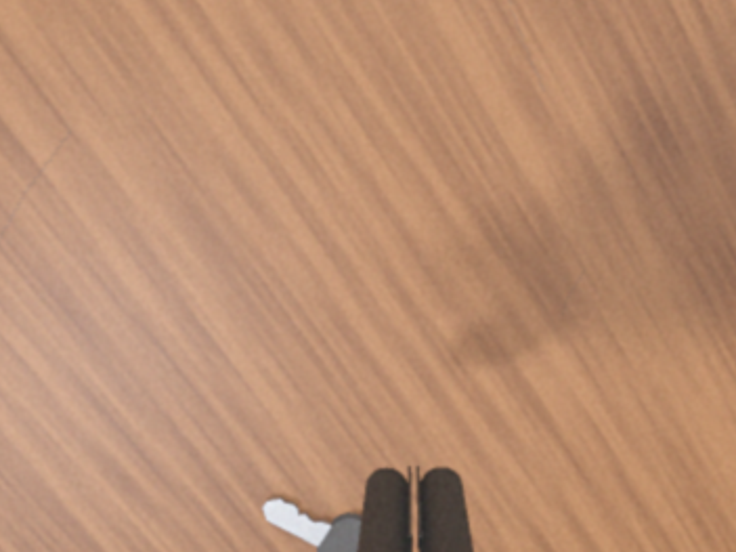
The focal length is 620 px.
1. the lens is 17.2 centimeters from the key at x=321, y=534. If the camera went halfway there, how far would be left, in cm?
8.6cm.
